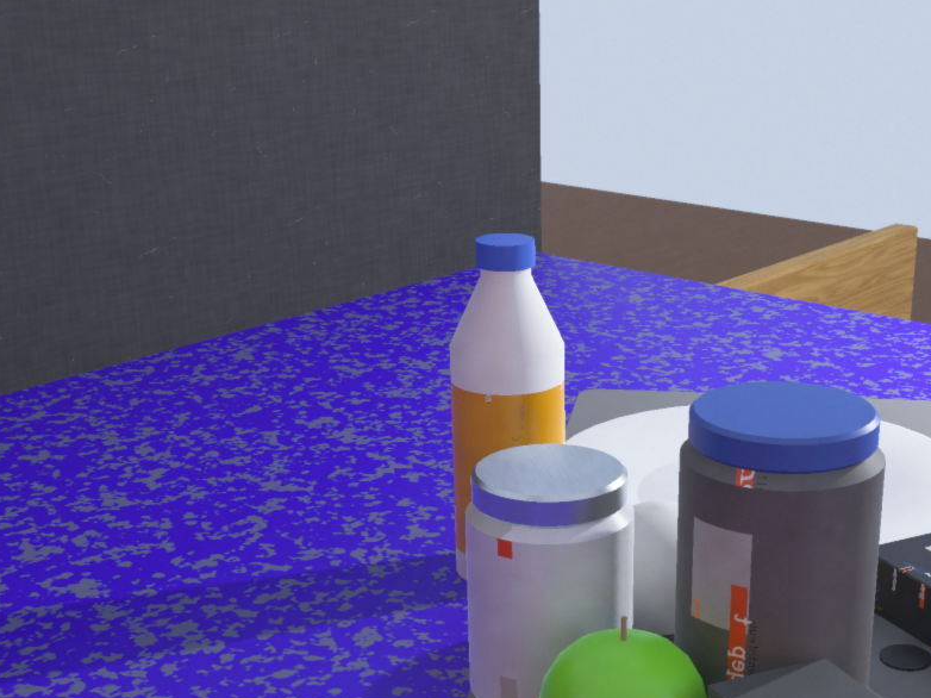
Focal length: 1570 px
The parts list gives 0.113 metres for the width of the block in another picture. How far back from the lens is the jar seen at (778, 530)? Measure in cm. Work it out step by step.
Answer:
True size ≈ 8.2 cm
Endpoints: (678, 537), (879, 542)
Size in pixels = sqrt((879 - 678)^2 + (542 - 537)^2) = 201 px
Distance = focal length * true size / size in pixels = 1570 * 8.2 / 201 = 64.0 cm
